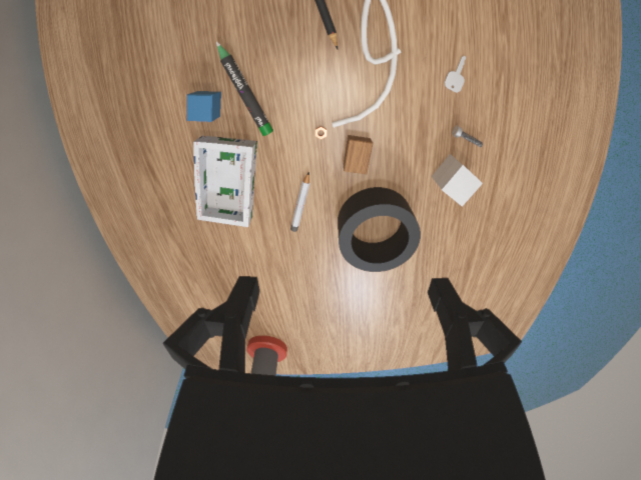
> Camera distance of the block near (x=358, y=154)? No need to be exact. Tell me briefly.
The depth is 31 centimetres.
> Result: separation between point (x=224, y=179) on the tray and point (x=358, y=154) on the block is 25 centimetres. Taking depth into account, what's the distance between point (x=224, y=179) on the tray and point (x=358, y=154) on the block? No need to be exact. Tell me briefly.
Straight line: 25 centimetres.
